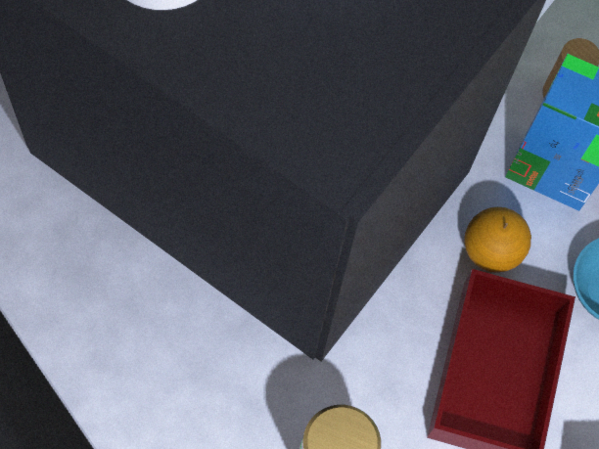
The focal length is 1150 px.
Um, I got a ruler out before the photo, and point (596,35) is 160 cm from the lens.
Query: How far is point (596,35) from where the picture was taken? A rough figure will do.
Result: 160 cm.
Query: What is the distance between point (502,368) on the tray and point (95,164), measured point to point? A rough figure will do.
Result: Approx. 55 cm.
